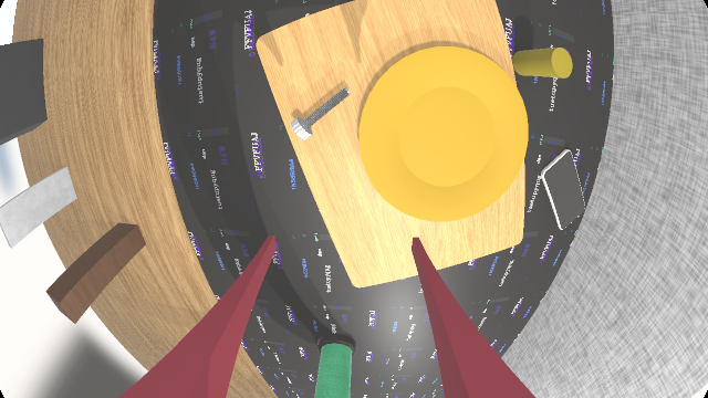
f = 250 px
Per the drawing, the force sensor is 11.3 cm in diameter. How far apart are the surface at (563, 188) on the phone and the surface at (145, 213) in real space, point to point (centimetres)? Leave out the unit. 192.7
